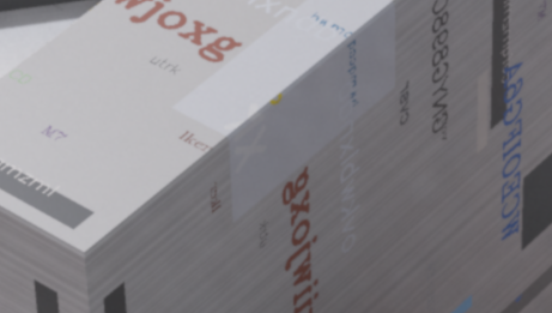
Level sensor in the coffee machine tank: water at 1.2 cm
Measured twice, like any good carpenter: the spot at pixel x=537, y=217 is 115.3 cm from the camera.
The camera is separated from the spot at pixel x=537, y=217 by 115.3 cm.
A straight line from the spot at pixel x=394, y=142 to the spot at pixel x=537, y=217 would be 11.6 cm long.
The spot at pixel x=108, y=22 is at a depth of 101.3 cm.
